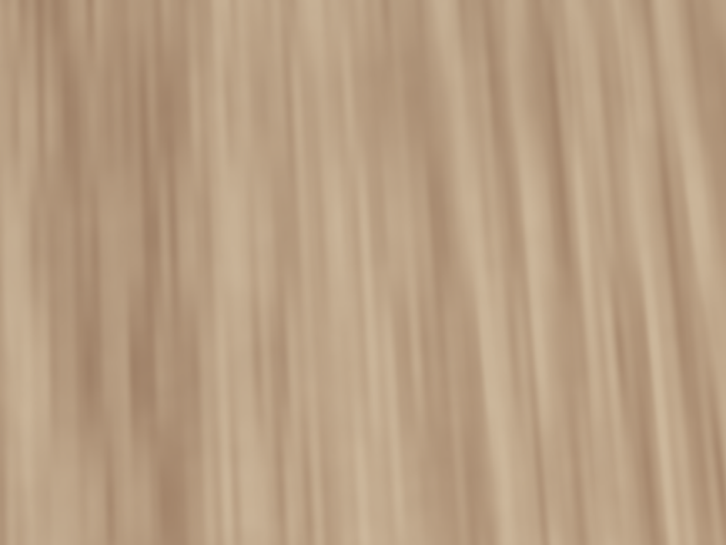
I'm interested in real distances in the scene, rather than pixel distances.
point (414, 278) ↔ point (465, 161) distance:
16mm
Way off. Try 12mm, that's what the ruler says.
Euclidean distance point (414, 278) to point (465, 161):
12mm
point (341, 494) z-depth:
322mm
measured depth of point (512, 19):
341mm
